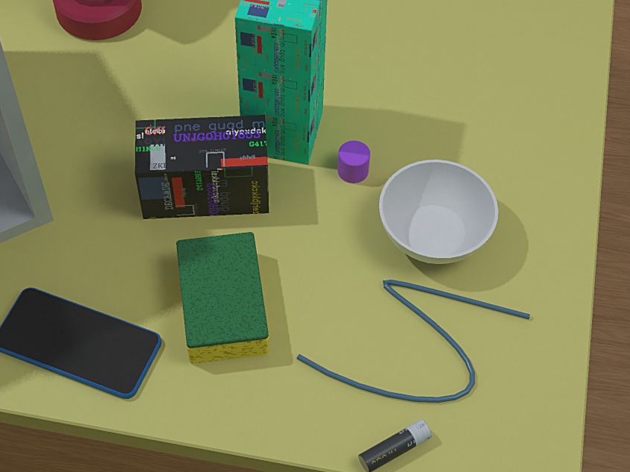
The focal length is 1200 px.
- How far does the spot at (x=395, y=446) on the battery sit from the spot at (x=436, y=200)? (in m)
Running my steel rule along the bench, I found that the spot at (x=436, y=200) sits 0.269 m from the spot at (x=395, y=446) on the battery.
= 0.269
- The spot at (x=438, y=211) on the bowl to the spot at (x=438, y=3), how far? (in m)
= 0.284
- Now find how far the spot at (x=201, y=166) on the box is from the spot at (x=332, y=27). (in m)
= 0.289
